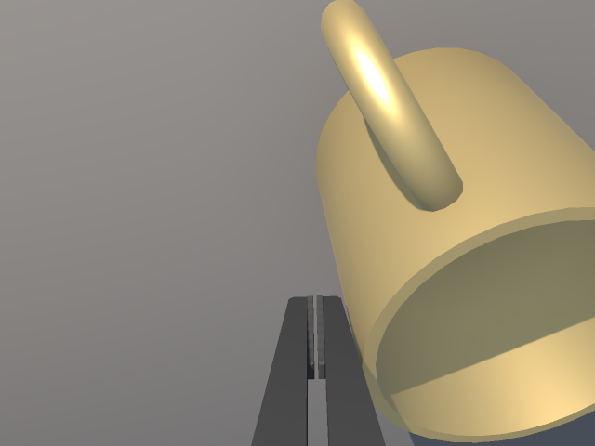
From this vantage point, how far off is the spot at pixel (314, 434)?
280 millimetres
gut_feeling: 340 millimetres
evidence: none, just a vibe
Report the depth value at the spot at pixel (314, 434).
280 millimetres
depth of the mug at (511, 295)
176 millimetres
